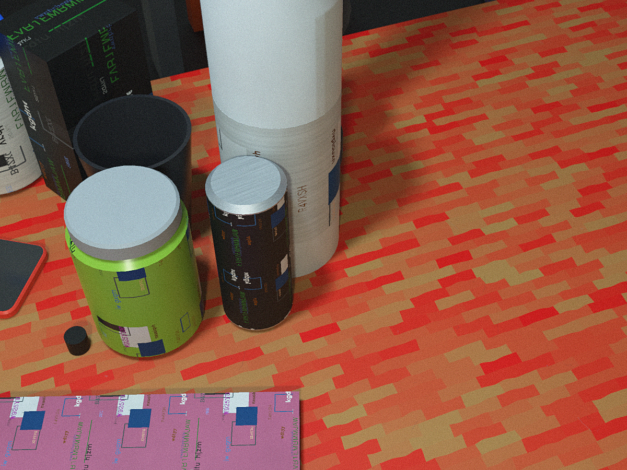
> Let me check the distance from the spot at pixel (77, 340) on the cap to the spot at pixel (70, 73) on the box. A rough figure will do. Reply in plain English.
Roughly 19 centimetres.
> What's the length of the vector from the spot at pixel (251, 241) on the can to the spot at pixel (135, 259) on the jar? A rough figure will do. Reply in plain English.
My estimate is 7 centimetres.
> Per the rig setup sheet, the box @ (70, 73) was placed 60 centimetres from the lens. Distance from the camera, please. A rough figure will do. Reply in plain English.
It's 60 centimetres away.
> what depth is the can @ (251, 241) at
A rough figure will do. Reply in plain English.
55 centimetres from the camera.
